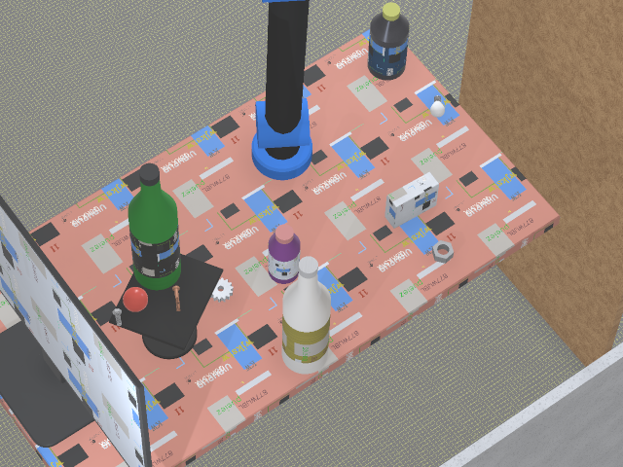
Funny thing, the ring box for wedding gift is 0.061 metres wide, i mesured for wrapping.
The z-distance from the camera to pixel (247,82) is 4.94 metres.
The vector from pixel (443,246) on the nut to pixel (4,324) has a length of 0.75 metres.
